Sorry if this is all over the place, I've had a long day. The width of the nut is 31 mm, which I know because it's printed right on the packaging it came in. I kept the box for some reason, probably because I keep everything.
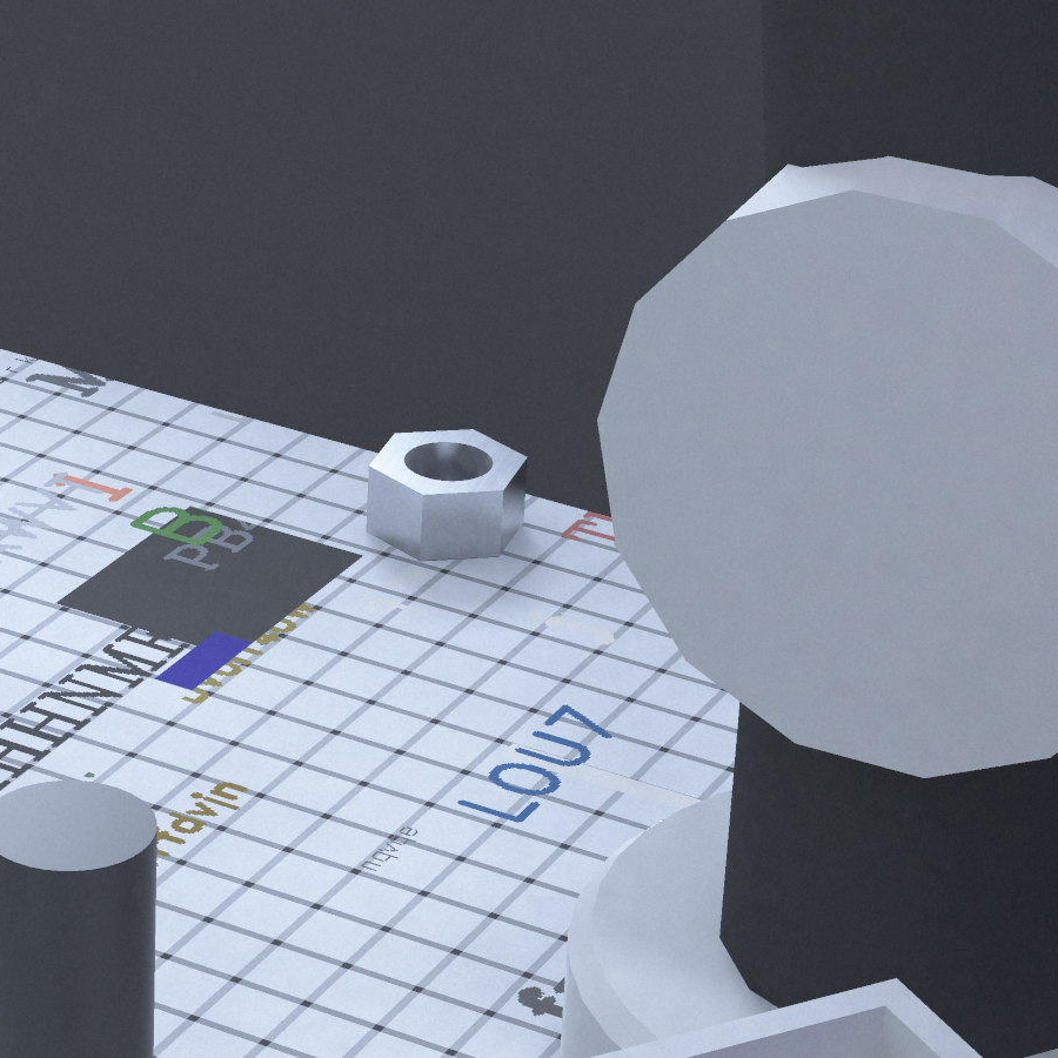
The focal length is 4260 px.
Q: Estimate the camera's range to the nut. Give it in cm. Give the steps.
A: Real span = 3.1 cm, as given
Edge pixels: (368, 495), (524, 495)
Apparent span = 524 - 368 = 156 px
Distance = focal length * real span / apparent span = 4260 * 3.1 / 156 = 84.7 cm
